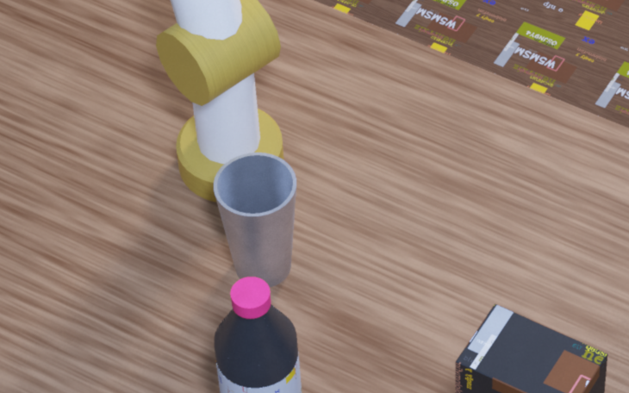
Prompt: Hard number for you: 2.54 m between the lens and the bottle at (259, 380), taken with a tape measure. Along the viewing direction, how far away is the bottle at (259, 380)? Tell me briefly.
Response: Seen from the camera, the bottle at (259, 380) lies at a depth of 2.54 m.

